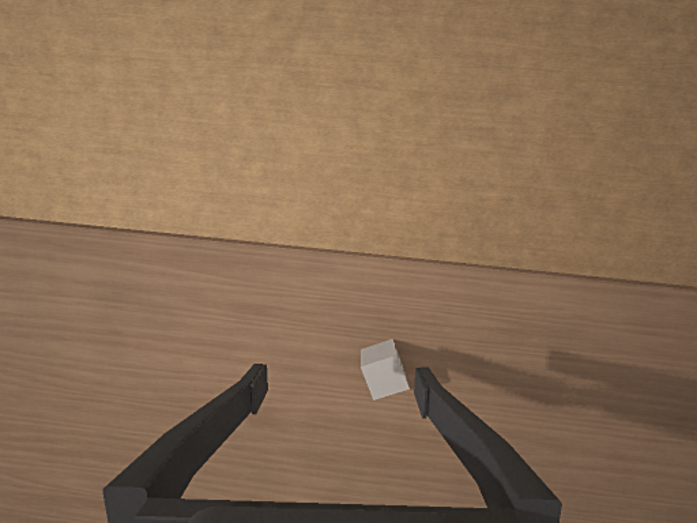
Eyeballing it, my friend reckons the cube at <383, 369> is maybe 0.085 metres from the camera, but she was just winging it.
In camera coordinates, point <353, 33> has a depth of 1.053 metres.
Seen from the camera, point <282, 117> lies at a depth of 1.109 metres.
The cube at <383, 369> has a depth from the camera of 0.222 metres.
